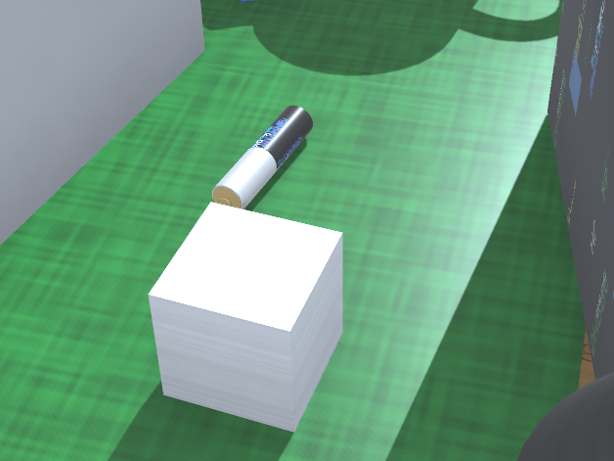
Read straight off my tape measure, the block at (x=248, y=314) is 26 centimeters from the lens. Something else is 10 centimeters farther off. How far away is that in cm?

36

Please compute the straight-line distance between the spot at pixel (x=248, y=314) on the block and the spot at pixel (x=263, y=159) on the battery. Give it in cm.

9.1

